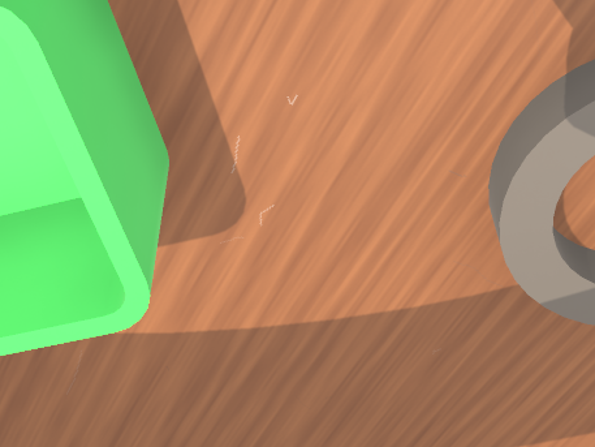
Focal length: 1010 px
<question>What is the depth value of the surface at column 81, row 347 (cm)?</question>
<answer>44.9</answer>
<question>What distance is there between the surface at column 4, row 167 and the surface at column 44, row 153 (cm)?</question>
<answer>1.8</answer>
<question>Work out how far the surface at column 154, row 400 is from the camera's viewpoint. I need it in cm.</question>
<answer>47</answer>
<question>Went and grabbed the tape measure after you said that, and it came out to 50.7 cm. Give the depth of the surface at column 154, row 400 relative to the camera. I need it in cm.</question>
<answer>50.7</answer>
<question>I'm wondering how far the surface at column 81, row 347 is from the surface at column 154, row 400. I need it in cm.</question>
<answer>4.9</answer>
